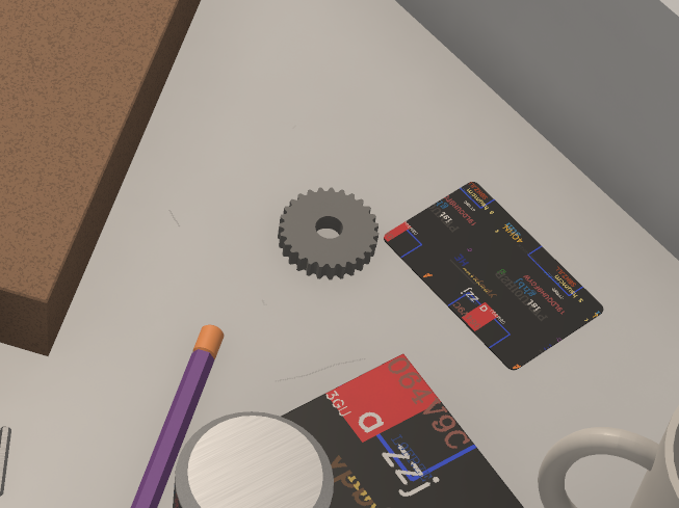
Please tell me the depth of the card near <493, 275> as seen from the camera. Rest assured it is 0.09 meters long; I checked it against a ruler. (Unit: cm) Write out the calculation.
Physical size = 9.0 cm, as given
Opposite edges: (429, 207), (559, 341)
Size in the image = sqrt((559 - 429)^2 + (341 - 207)^2) = 187 px
Focal length ≈ 2100 px
Depth = focal length * physical size / size in the image = 2100 * 9.0 / 187 = 101.1 cm
